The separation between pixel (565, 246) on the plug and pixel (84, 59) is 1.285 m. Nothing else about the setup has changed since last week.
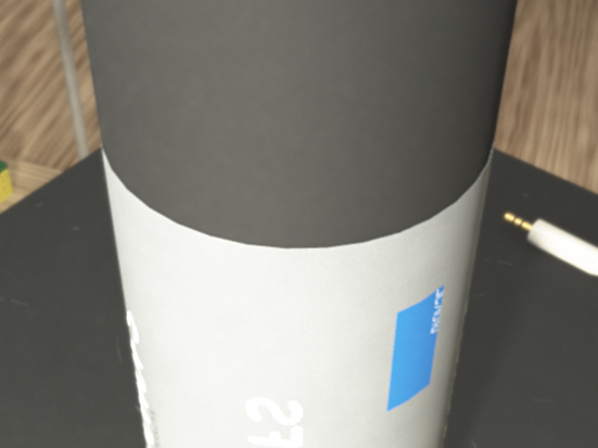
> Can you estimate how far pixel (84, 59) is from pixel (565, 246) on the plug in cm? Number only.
128.5
